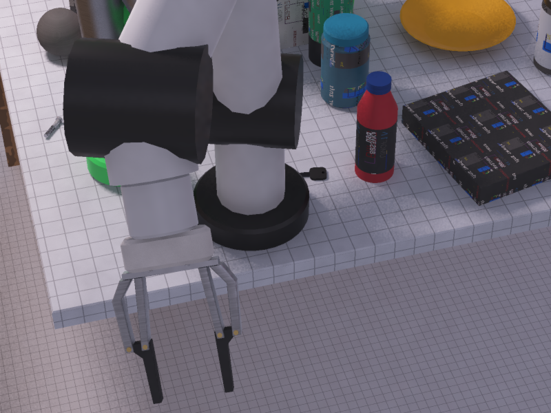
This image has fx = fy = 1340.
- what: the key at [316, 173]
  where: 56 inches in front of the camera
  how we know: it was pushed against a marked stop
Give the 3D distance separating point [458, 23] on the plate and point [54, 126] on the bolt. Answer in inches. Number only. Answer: 19.9
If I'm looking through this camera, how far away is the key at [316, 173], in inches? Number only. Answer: 56
